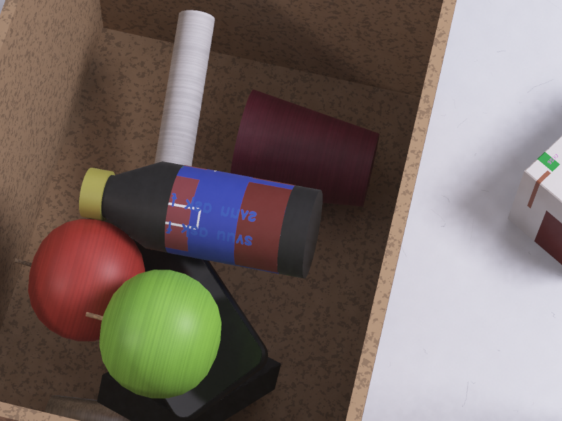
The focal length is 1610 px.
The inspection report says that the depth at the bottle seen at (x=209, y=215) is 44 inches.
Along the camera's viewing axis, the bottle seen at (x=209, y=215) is 44 inches out.
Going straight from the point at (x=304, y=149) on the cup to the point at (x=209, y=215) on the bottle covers 8 inches.
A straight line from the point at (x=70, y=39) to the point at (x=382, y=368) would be 15 inches long.
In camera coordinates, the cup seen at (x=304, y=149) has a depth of 52 inches.
